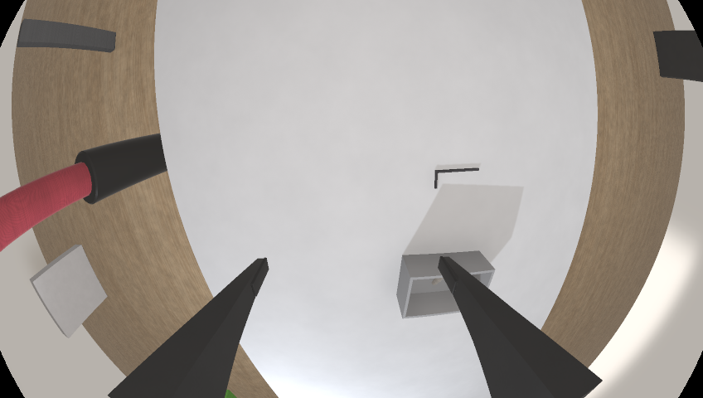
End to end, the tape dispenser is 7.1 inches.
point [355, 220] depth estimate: 9.9 inches
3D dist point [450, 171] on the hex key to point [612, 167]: 69.4 inches
